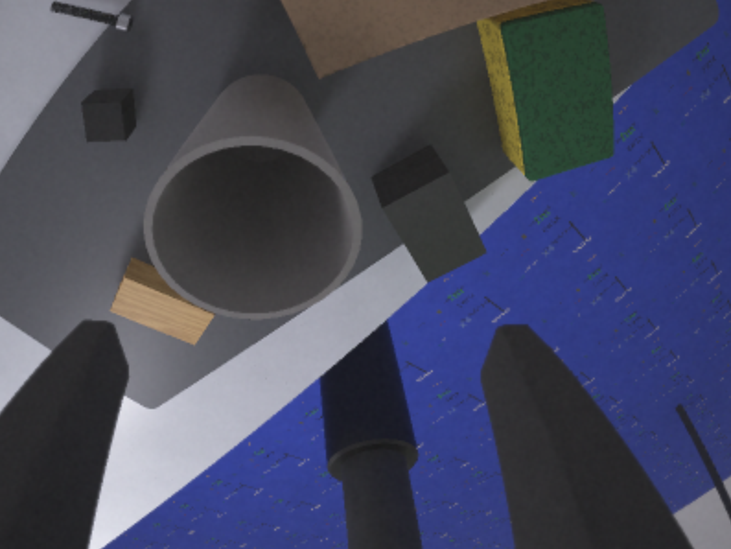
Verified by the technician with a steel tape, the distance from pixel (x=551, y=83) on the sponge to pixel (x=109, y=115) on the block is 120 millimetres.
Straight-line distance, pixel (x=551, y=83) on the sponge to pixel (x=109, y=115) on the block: 120 millimetres.
